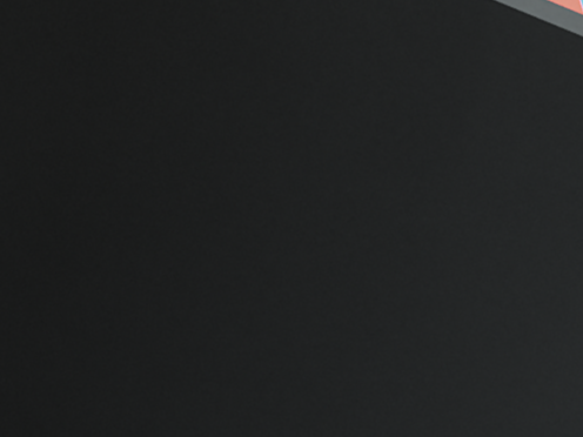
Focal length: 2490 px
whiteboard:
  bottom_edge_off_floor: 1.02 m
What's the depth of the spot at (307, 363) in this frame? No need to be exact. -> approximately 0.24 m
